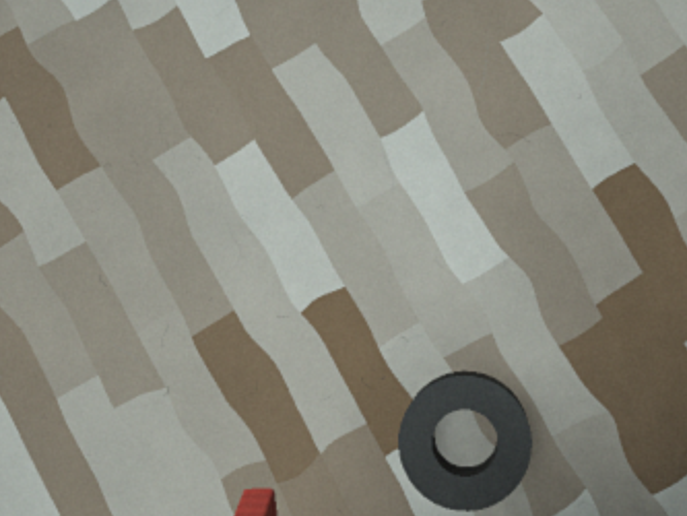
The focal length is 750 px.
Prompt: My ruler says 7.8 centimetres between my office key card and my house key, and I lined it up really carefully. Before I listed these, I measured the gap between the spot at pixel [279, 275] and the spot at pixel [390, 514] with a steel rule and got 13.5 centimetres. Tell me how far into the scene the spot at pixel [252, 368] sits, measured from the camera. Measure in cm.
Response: about 39.9 centimetres

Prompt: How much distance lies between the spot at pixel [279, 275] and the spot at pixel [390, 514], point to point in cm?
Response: 13.5 centimetres

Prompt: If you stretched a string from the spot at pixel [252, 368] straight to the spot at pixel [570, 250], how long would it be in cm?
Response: about 17.5 centimetres

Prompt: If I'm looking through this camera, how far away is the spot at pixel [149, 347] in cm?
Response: about 41 centimetres

